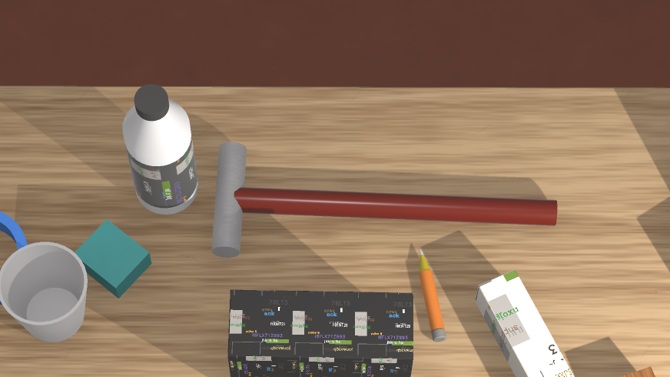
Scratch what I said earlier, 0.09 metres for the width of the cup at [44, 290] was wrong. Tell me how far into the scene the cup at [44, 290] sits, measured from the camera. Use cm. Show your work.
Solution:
True size ≈ 8.8 cm
Endpoints: (11, 254), (82, 320)
Apparent size = sqrt((82 - 11)^2 + (320 - 254)^2) = 97 px
Focal length ≈ 1780 px
Distance from the camera = focal length * true size / apparent size = 1780 * 8.8 / 97 = 161.5 cm
